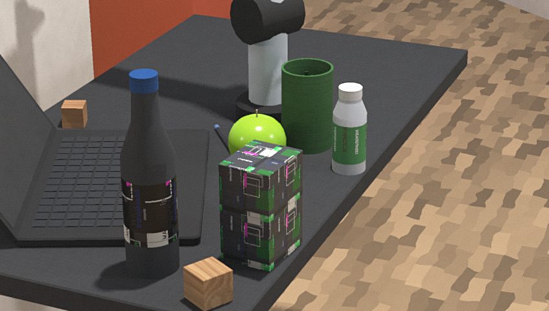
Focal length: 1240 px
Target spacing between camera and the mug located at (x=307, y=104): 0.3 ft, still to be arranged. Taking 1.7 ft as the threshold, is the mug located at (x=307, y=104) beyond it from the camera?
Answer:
yes
